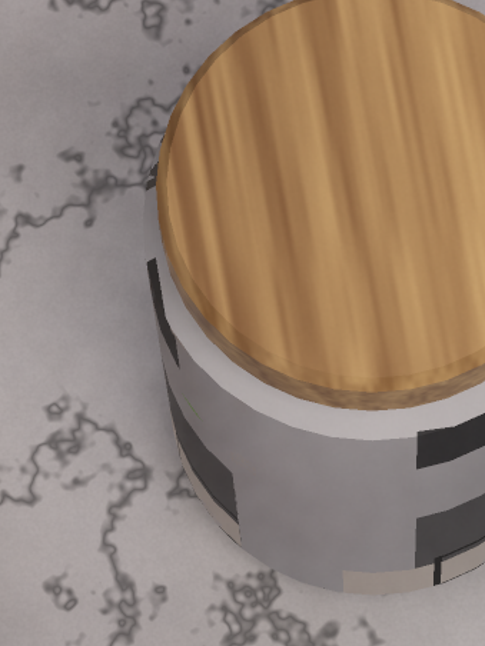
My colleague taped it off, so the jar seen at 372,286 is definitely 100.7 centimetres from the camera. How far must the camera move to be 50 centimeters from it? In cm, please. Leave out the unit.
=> 50.7
